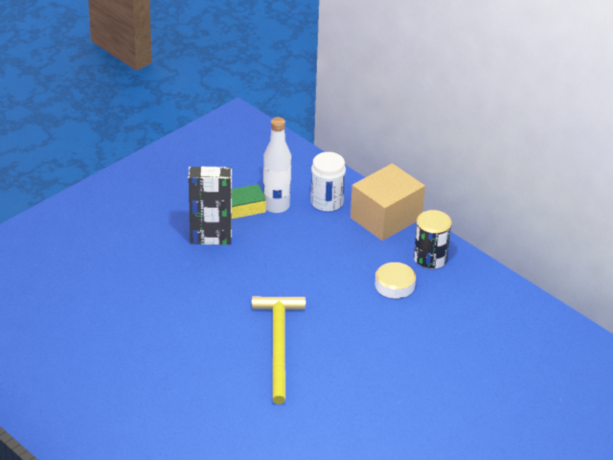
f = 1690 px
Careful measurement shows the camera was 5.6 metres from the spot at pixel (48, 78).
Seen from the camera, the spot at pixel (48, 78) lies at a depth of 5.6 metres.
